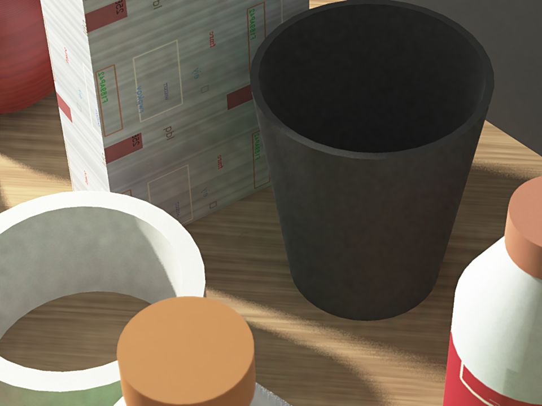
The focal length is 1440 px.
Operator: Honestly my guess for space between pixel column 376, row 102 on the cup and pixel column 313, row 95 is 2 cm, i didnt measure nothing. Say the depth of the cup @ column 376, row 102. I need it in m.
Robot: 0.553 m
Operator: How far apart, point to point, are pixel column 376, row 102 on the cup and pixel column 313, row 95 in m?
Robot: 0.026 m
